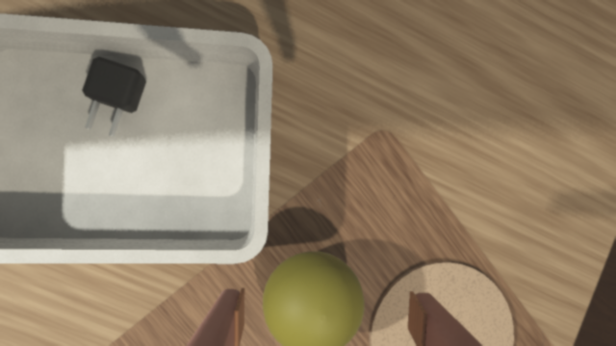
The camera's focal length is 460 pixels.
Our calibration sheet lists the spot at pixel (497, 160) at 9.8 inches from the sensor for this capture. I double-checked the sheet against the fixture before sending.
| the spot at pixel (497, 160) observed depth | 9.8 inches. |
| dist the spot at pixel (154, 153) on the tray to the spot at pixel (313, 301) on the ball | 4 inches. |
